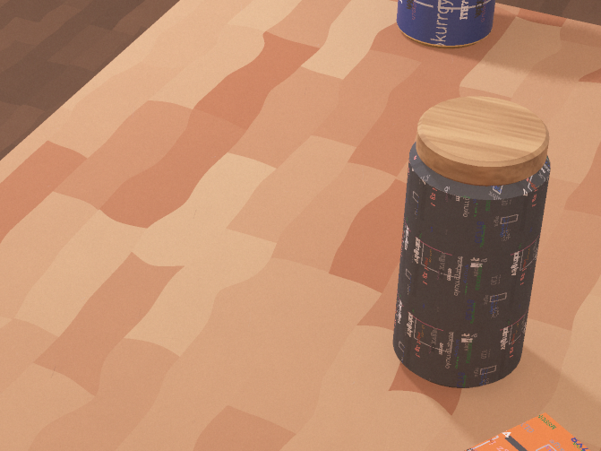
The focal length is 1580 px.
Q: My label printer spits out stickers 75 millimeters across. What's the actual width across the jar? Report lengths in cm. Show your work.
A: Depth ~ 84.5 cm
Edges: (402, 235), (537, 249)
Size in the image = sqrt((537 - 402)**2 + (249 - 235)**2) = 136 px
Physical size = depth * size in the image / focal length = 84.5 * 136 / 1580 = 7.3 cm
